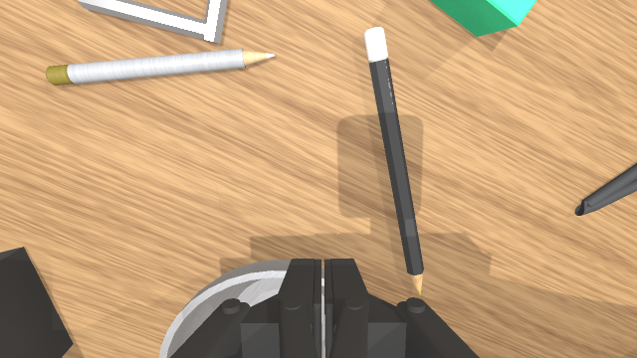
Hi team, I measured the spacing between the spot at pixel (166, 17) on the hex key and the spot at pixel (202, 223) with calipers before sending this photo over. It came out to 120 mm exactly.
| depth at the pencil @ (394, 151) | 210 mm |
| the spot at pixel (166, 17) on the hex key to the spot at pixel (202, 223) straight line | 120 mm |
